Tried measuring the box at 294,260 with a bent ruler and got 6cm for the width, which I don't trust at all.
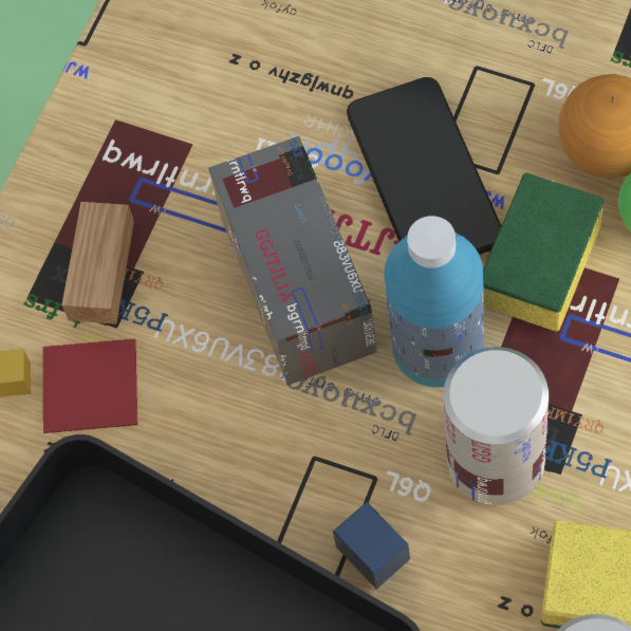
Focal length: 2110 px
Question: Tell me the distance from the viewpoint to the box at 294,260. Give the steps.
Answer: Physical size ~ 6.9 cm
Edges: (246, 278), (342, 240)
Size in pixels = sqrt((342 - 246)**2 + (278 - 240)**2) = 103 px
Depth = focal length * physical size / size in pixels = 2110 * 6.9 / 103 = 141.3 cm
